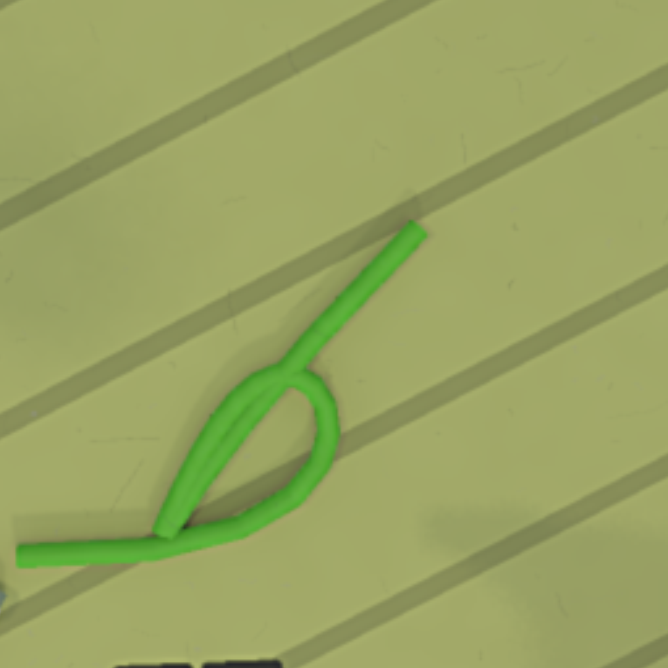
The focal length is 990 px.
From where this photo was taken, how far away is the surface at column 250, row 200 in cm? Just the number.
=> 23.2
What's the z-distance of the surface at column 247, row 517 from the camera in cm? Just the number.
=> 23.9
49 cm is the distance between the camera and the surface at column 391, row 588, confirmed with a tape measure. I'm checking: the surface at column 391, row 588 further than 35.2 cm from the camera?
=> yep
